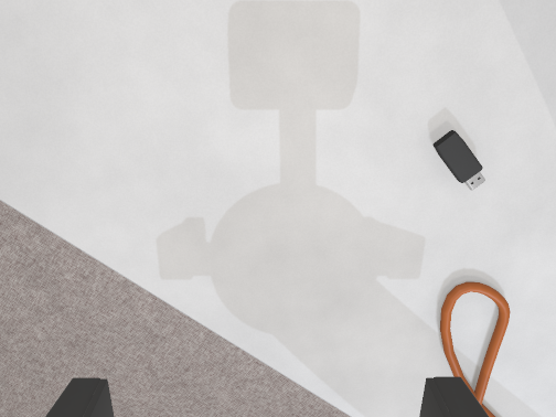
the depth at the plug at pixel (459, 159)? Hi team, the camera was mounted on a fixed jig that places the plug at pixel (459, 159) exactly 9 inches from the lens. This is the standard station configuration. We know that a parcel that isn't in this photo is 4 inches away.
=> The camera is 9 inches from the plug at pixel (459, 159).
